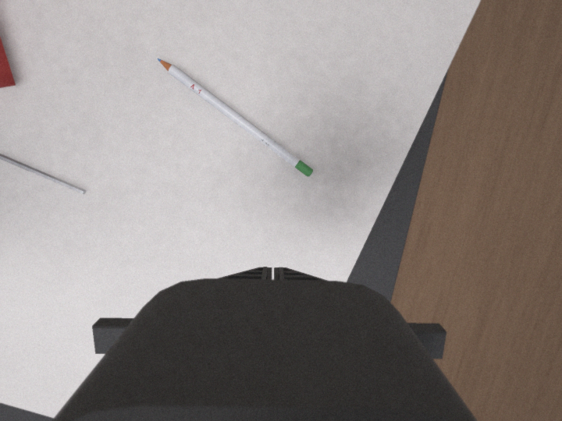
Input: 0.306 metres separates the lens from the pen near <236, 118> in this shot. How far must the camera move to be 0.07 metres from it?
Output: Going by the figure you gave, it's 0.236 metres.
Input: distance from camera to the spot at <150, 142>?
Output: 0.317 metres.
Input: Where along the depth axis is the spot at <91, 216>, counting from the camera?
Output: 0.329 metres from the camera.
